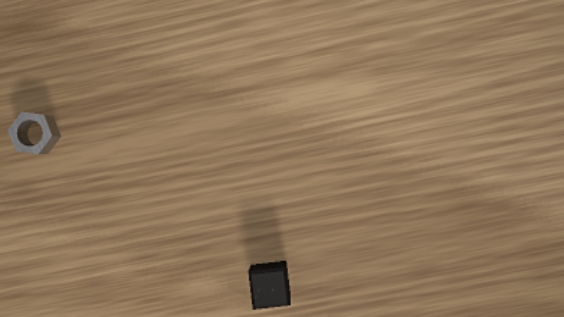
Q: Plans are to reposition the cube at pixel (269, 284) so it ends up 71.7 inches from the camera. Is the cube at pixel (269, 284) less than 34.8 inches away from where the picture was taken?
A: Yes
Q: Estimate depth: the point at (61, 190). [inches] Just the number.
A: 10.2
